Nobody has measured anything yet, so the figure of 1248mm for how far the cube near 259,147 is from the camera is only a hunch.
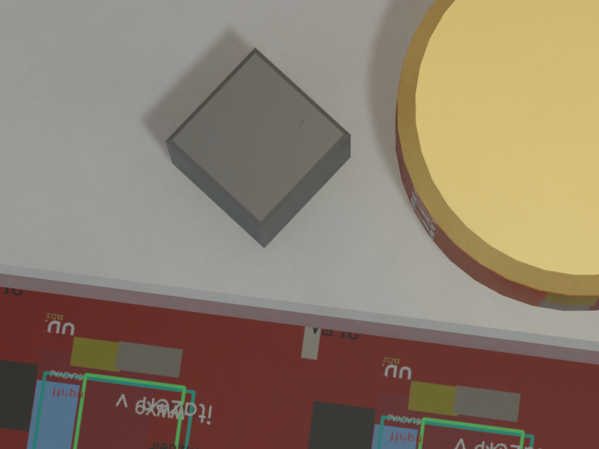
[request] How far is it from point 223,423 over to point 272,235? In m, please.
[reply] I'd say 0.664 meters.
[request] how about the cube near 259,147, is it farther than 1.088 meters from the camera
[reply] No.
